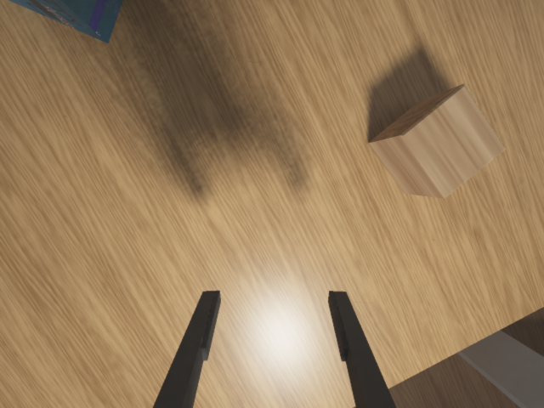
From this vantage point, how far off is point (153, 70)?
About 21.4 centimeters.

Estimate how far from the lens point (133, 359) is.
About 23.7 centimeters.

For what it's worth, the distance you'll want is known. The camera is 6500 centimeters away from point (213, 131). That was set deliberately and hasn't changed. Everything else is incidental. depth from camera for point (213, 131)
About 22.3 centimeters, going by the photo. Is 6500 centimeters a typo?

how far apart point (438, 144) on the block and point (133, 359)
About 28.4 centimeters.

